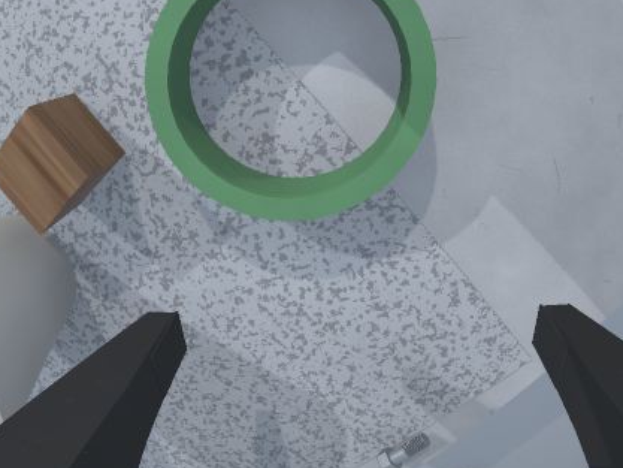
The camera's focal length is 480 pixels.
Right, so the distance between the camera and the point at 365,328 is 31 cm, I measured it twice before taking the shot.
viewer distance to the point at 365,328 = 31 cm
